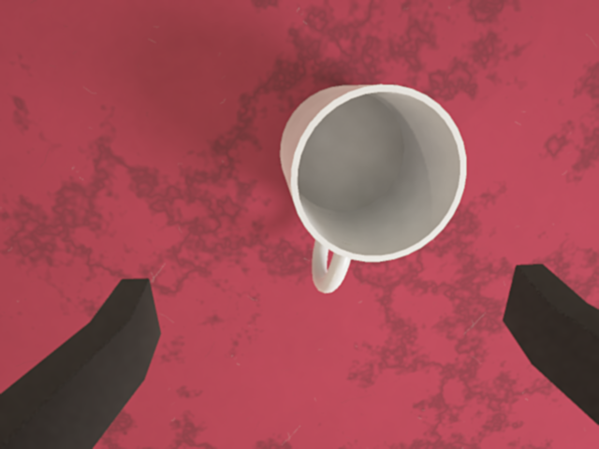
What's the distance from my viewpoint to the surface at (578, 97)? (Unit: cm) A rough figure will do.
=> About 32 cm
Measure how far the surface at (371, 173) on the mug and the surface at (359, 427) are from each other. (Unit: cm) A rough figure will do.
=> About 22 cm
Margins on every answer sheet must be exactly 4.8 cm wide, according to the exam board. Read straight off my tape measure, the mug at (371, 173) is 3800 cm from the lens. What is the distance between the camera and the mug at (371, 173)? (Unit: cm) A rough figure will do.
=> Roughly 32 cm. The 3800 cm figure must have the wrong number or unit.
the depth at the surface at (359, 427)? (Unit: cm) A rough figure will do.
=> About 38 cm
